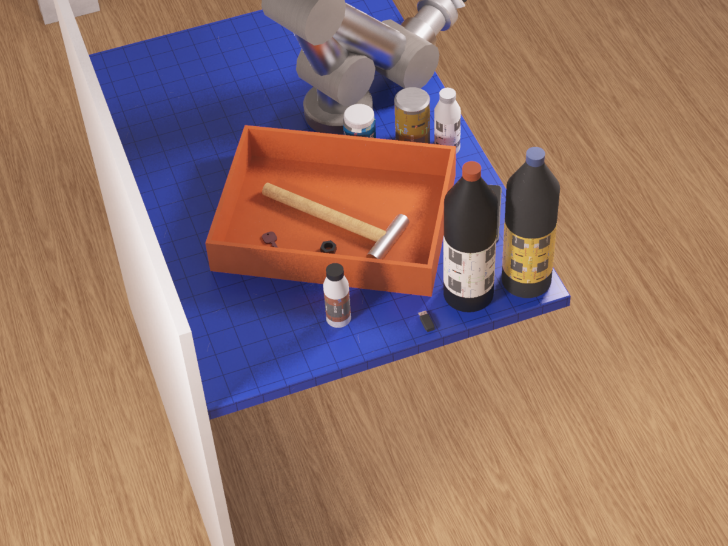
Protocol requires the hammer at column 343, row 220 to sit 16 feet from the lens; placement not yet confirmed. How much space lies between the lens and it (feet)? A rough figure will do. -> 9
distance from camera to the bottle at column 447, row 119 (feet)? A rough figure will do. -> 9
